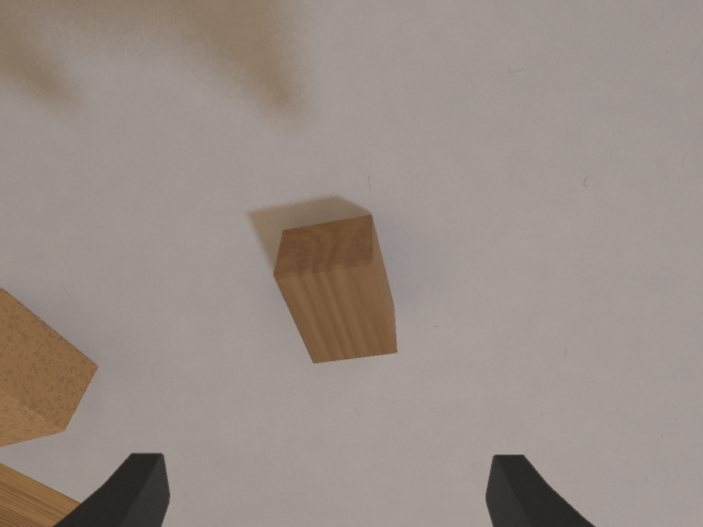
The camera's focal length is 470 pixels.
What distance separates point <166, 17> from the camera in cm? Around 13.8 cm.
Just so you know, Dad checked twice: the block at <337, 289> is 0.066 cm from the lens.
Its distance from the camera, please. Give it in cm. I think there's been a mix-up: it looks like 16.8 cm, not 0.066 cm.
